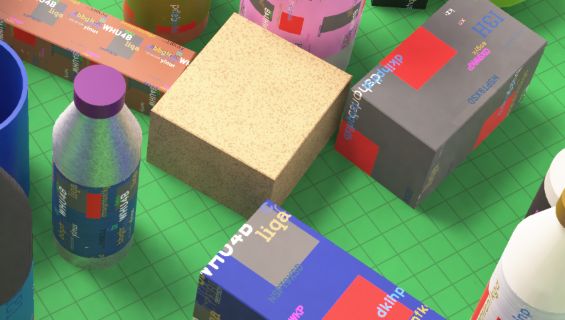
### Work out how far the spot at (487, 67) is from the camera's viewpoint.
It's about 100.3 cm away.

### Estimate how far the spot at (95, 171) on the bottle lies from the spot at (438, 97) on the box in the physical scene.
approx 25.4 cm

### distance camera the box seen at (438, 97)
I'd estimate 98.2 cm.

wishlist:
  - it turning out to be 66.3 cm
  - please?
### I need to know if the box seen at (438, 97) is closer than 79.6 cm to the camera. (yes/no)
no

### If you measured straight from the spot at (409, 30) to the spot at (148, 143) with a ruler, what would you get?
approx 24.1 cm

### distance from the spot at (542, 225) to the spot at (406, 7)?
Roughly 33.4 cm in a straight line.

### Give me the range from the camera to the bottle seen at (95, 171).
I'd estimate 86 cm.

